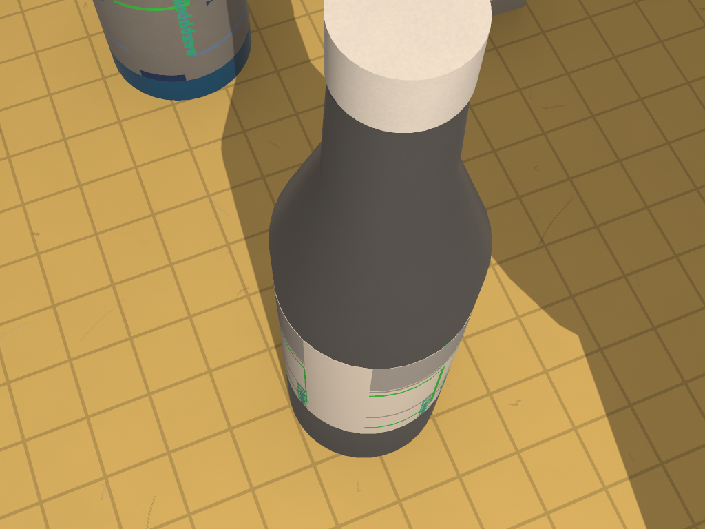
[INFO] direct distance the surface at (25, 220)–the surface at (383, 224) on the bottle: 9.6 inches
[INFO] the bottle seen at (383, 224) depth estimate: 8.3 inches
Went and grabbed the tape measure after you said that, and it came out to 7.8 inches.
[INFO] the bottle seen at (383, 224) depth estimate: 7.8 inches
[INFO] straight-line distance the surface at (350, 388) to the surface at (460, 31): 5.2 inches
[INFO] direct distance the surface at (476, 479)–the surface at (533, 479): 0.8 inches
